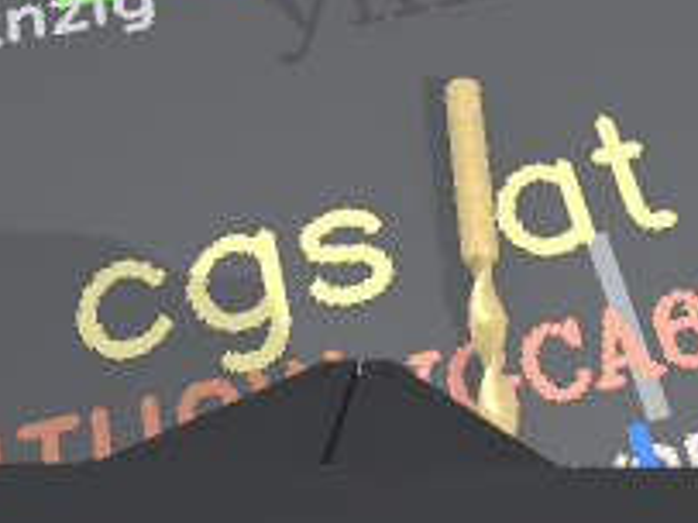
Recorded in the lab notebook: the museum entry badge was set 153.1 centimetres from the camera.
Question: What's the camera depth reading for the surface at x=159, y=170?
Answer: 21.2 centimetres

